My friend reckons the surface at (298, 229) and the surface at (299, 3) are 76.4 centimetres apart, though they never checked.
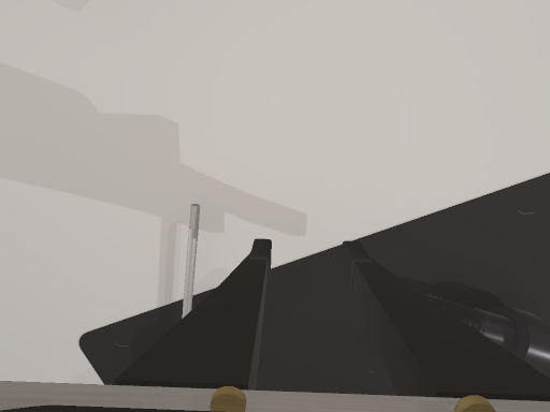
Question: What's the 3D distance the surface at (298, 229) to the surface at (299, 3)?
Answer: Approx. 8.8 centimetres

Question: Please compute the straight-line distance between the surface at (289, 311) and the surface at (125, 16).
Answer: Approx. 14.3 centimetres

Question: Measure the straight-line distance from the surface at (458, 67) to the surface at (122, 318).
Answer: Approx. 18.7 centimetres

